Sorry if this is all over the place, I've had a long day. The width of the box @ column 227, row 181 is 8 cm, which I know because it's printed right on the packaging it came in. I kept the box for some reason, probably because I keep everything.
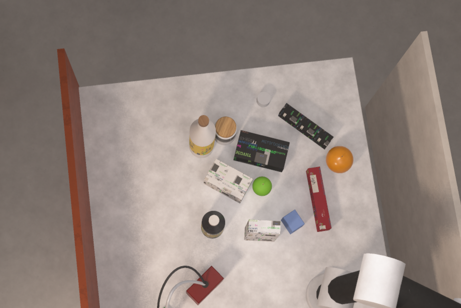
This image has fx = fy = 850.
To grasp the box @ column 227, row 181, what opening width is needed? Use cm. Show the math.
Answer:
Actual span ≈ 8.0 cm (from the question)
So the width is 8.0 cm.
